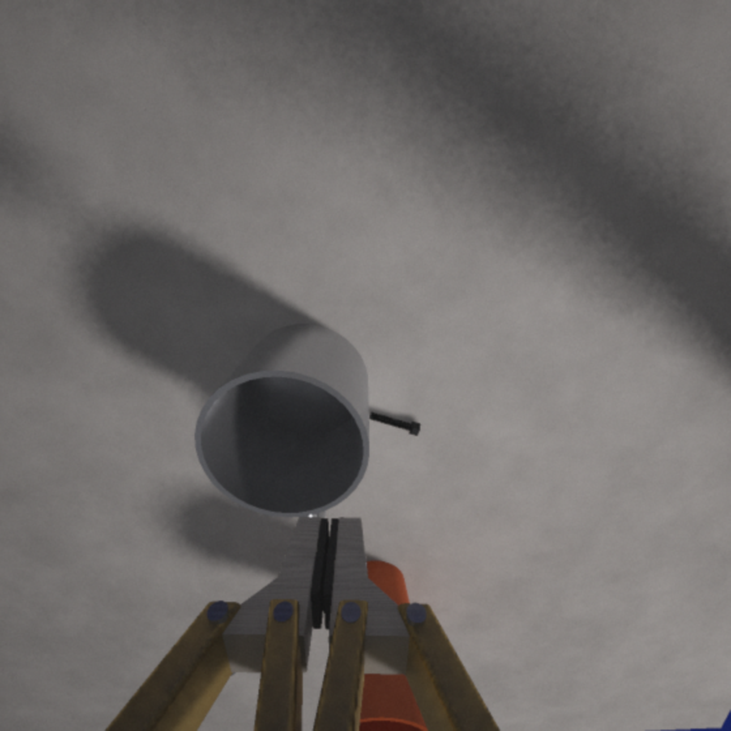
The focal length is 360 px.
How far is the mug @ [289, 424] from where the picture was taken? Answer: 255 mm
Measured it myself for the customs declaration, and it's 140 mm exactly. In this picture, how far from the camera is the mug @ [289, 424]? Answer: 140 mm
